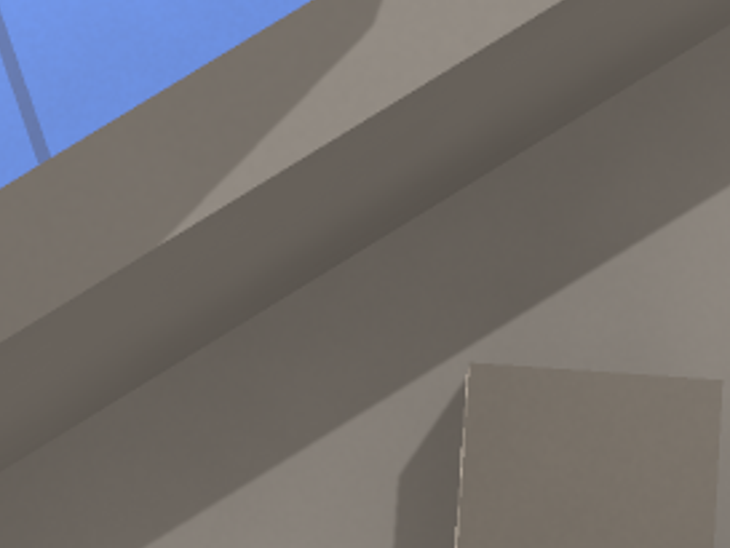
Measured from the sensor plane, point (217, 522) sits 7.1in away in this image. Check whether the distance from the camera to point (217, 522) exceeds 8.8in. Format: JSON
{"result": false}
